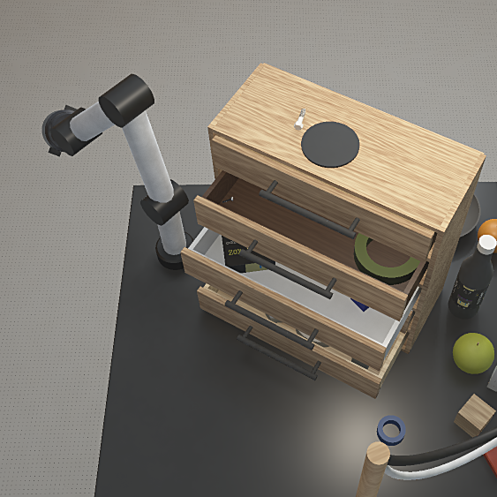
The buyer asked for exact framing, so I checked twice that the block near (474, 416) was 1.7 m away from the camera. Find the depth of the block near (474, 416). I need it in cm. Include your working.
Depth = 170.0 cm (as stated)
There's nothing to calculate: the depth is 170.0 cm.
